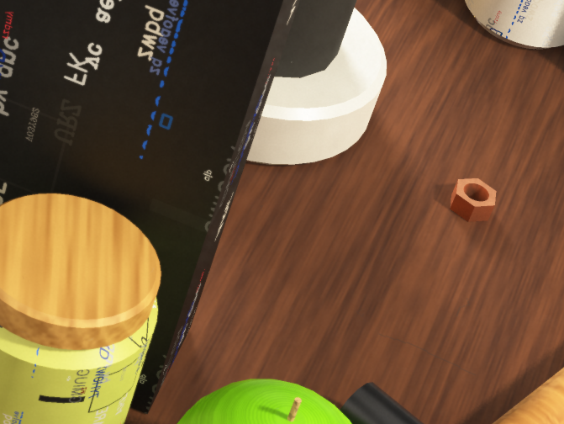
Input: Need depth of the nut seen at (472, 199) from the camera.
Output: approx. 0.95 m
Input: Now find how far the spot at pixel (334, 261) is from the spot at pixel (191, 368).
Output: approx. 0.11 m
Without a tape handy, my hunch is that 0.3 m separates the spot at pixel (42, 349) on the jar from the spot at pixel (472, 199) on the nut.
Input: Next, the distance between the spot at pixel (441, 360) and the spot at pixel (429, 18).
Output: approx. 0.26 m
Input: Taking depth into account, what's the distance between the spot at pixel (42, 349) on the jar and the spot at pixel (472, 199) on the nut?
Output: approx. 0.31 m
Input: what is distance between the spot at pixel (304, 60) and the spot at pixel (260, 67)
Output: approx. 0.25 m
